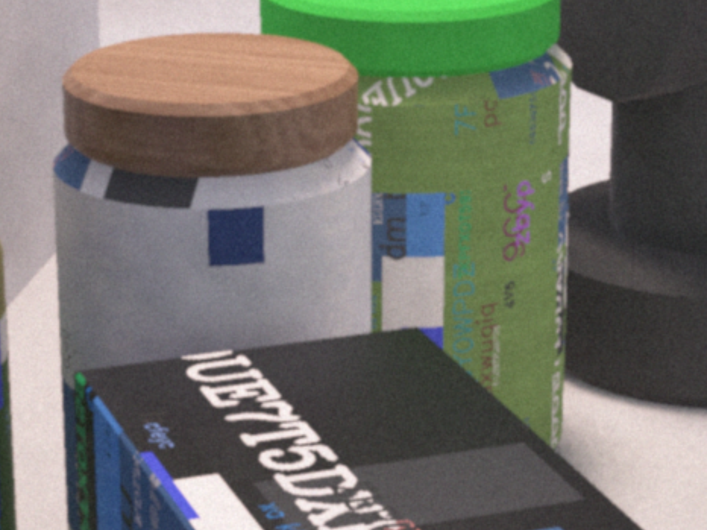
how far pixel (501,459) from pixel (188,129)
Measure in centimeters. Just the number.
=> 10
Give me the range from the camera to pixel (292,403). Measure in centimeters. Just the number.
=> 48
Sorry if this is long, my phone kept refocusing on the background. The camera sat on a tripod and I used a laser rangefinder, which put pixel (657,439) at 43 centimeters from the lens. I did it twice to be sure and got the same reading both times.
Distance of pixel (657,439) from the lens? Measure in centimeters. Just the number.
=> 43
